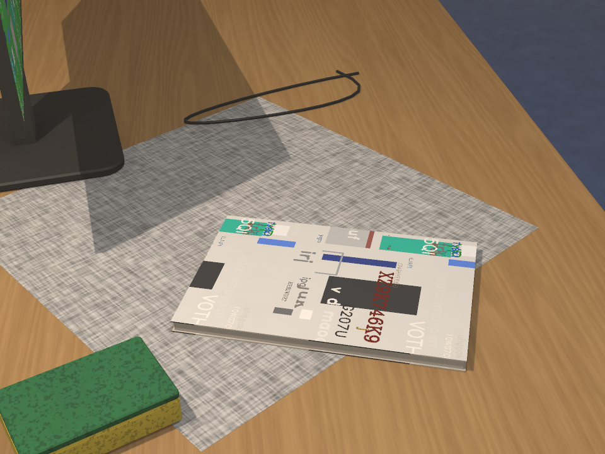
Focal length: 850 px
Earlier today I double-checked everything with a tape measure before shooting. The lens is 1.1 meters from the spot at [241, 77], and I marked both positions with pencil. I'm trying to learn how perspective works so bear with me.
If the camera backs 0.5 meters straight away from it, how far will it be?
1.6 meters
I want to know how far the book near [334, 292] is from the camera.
0.704 meters
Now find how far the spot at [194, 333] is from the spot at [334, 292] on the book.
0.12 meters
